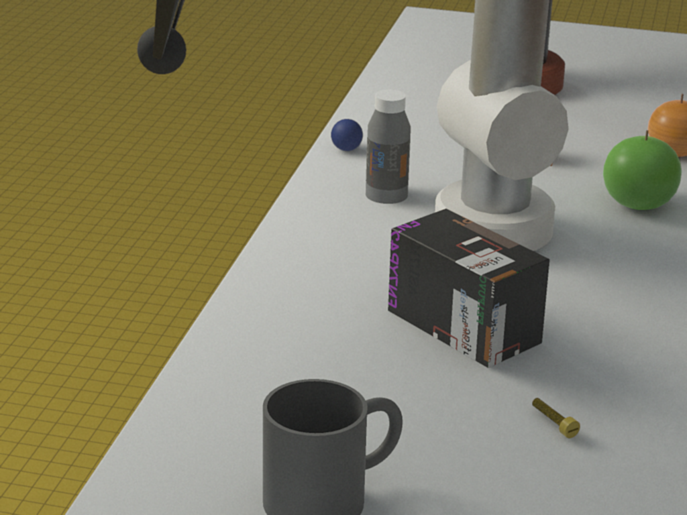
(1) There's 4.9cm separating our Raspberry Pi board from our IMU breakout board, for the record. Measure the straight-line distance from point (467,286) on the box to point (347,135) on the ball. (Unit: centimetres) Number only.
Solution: 42
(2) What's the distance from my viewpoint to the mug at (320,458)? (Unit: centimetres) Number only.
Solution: 106.3
